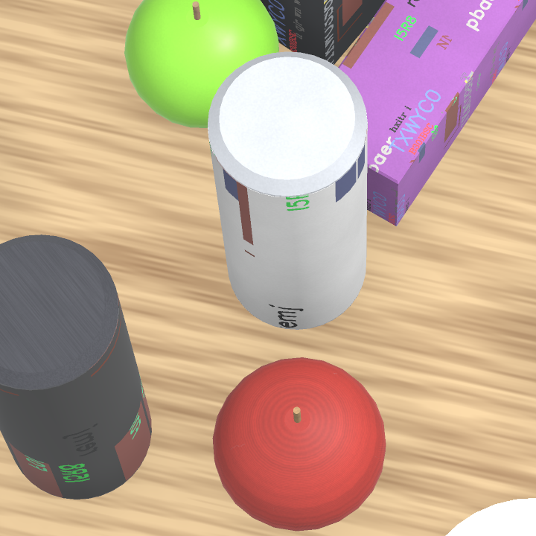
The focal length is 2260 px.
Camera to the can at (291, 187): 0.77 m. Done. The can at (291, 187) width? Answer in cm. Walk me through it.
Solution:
Depth = 77.0 cm (given)
Opposite edges: (216, 190), (366, 190)
Apparent size = 366 - 216 = 150 px
Real size = depth * apparent size / focal length = 77.0 * 150 / 2260 = 5.1 cm
